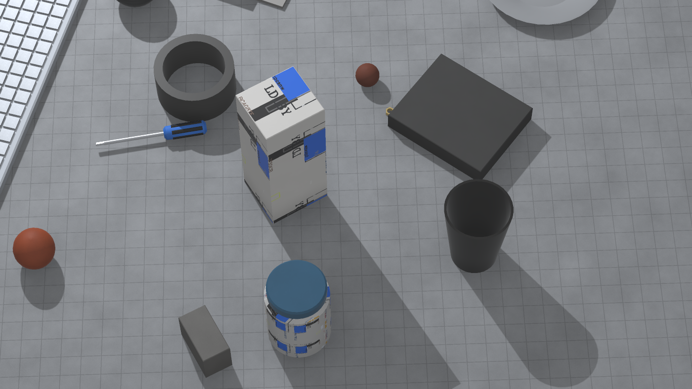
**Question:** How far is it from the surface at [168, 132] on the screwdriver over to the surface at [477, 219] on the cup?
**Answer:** About 1.3 ft

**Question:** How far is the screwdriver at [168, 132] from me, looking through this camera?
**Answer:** About 7.4 ft

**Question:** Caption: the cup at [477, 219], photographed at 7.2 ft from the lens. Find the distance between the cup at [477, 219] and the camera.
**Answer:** 7.2 ft

